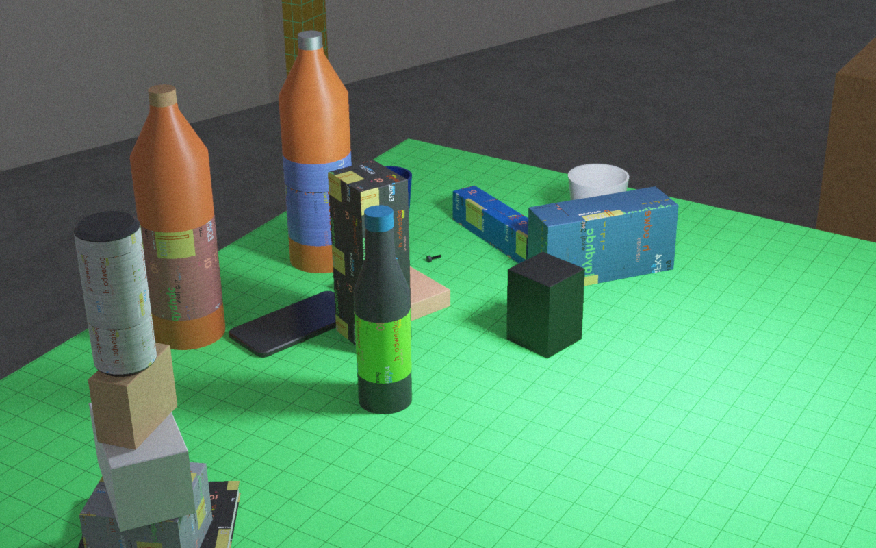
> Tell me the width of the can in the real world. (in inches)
Approximately 2.1 inches.
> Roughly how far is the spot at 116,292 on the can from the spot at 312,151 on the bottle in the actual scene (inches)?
Just about 24.6 inches.
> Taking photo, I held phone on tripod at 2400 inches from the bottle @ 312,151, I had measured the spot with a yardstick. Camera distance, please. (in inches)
It looks closer to 66.6 inches, so I'd double-check that 2400 inches.
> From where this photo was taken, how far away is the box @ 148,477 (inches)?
The box @ 148,477 sits about 45.4 inches away.
